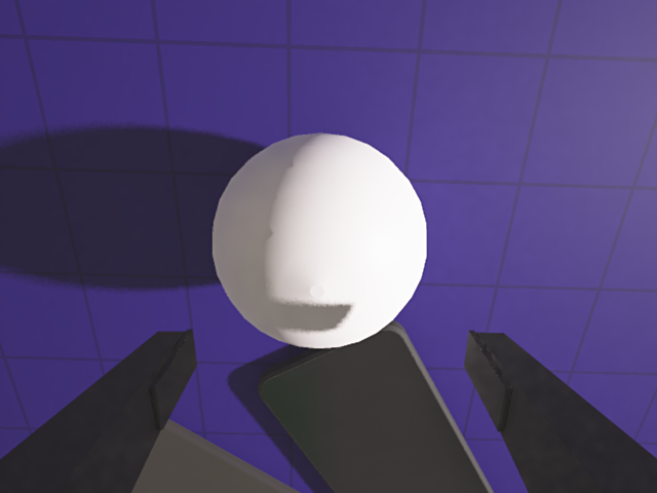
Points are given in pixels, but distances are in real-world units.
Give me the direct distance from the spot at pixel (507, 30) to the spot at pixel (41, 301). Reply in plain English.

The 3D distance between the spot at pixel (507, 30) and the spot at pixel (41, 301) comes to 21.6 cm.

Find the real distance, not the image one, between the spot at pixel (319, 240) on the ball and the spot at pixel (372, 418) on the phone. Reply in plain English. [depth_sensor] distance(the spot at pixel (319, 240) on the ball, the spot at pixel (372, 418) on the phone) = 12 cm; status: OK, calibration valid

The spot at pixel (319, 240) on the ball and the spot at pixel (372, 418) on the phone are 12 cm apart.

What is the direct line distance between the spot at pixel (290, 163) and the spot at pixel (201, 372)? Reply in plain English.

The spot at pixel (290, 163) and the spot at pixel (201, 372) are 12.1 cm apart.

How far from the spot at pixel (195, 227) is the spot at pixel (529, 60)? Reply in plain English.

The distance from the spot at pixel (529, 60) to the spot at pixel (195, 227) is 12.9 cm.

